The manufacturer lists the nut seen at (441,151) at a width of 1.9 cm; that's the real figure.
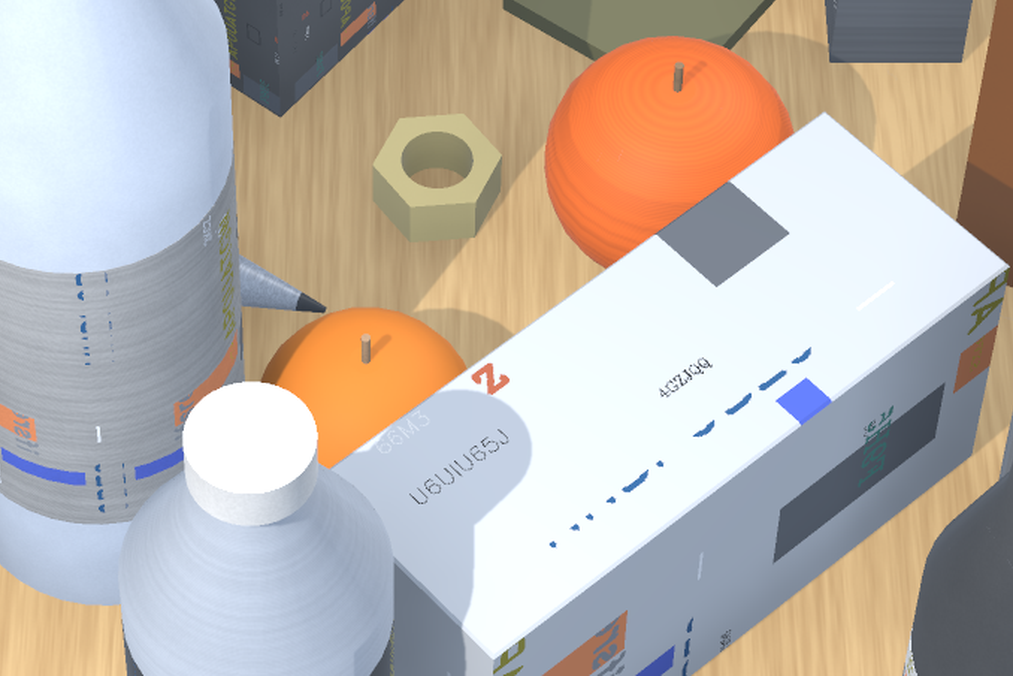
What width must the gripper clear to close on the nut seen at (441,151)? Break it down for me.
Real size ~ 1.9 cm (your figure)
So the width is 1.9 cm.
